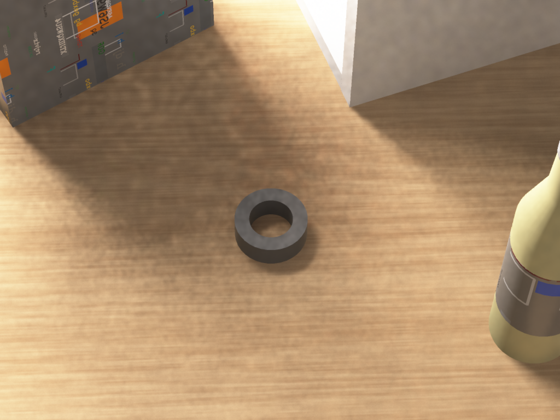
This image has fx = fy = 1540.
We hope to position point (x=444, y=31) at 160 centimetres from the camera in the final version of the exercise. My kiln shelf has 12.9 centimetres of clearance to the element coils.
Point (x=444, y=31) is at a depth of 116.4 centimetres.
